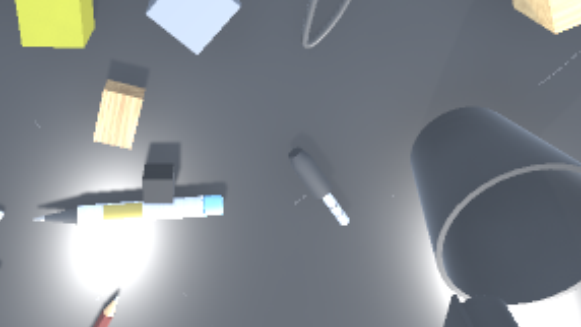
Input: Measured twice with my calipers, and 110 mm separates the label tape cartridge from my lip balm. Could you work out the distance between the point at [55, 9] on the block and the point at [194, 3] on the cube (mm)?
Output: My estimate is 67 mm.
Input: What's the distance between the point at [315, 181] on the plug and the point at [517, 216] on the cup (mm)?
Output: It comes to 117 mm.
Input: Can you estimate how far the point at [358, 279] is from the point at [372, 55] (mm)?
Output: Straight line: 167 mm.
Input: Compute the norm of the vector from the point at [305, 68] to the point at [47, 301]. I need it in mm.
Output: I get 247 mm.
